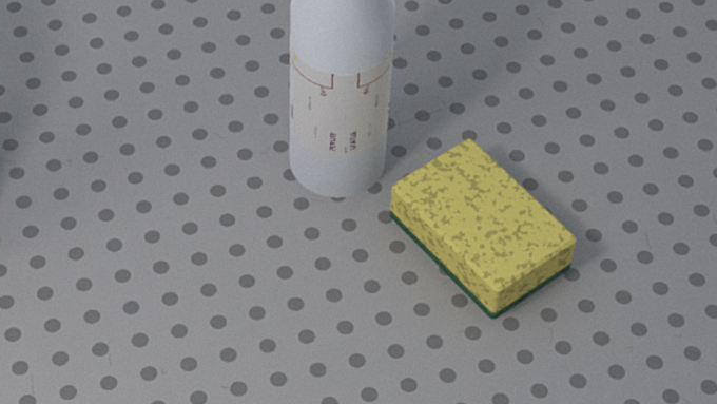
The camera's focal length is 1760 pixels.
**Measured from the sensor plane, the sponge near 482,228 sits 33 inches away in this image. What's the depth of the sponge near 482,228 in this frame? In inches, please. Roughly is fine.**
33 inches

